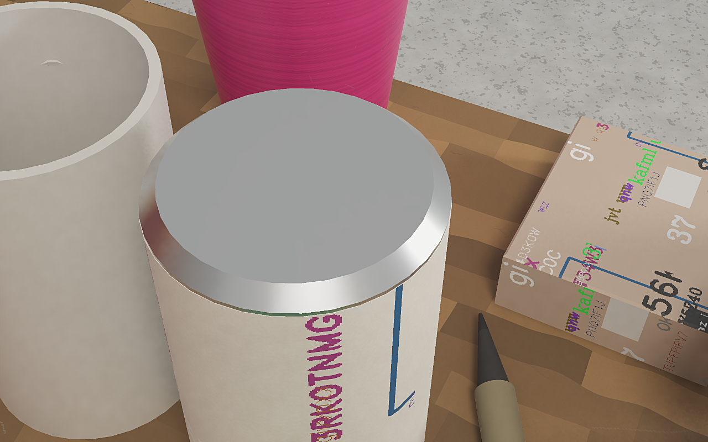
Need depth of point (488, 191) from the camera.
Roughly 14.6 inches.
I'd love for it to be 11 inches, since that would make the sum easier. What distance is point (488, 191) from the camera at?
14.6 inches or so.
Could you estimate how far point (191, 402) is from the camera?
It's about 8.9 inches away.
